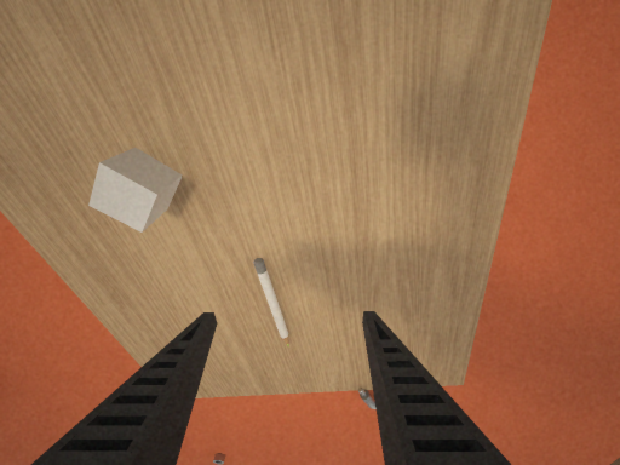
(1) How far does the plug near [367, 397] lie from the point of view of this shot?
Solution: 0.28 m.
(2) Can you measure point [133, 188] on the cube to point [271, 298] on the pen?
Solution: 0.12 m.
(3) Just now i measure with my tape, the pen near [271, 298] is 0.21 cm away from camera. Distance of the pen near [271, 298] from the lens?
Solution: That 0.21 cm doesn't fit this picture. I'd estimate 0.21 m.
